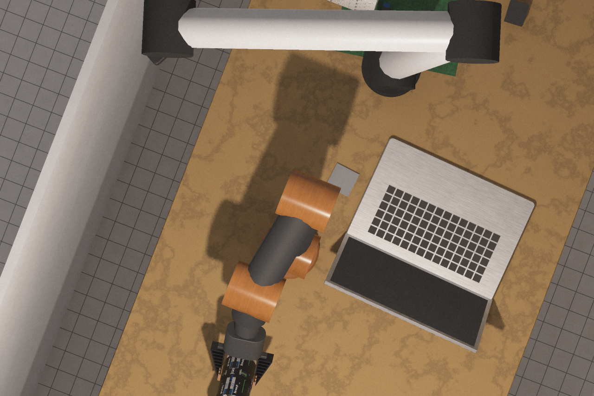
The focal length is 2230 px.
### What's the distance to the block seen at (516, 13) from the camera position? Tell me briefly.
Around 4.78 metres.

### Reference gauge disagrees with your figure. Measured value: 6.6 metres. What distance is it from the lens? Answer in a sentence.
That's 6.6 metres.

